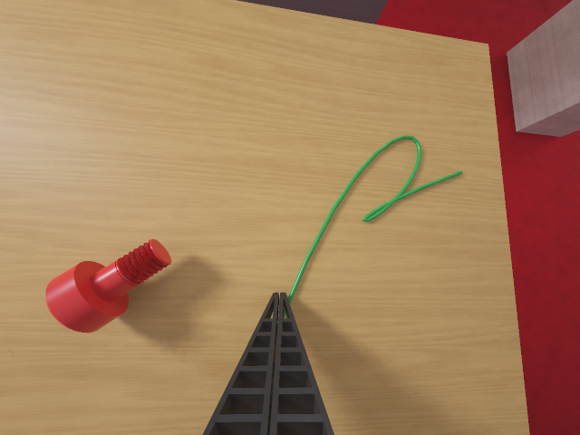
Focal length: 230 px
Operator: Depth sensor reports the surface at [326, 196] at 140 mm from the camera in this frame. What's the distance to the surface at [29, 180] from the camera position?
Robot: approx. 119 mm
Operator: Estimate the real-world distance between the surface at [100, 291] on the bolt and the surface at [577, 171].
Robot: approx. 1288 mm
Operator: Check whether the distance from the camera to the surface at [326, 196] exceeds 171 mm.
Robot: no
